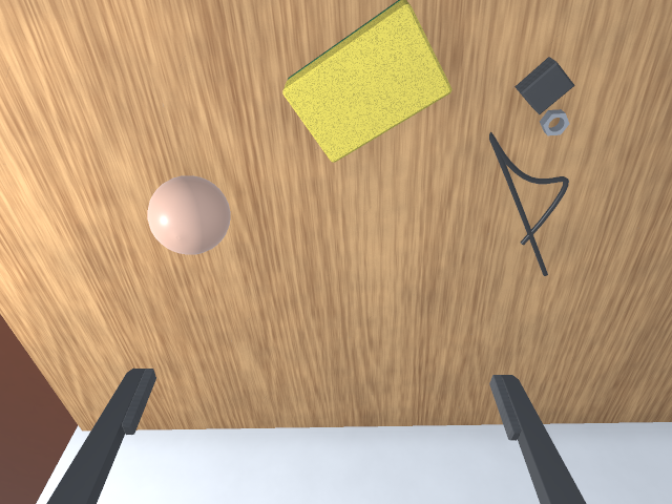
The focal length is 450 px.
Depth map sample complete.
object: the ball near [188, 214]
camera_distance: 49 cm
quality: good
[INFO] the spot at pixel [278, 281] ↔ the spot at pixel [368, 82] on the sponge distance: 32 cm
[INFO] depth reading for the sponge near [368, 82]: 44 cm
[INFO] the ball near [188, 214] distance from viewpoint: 49 cm
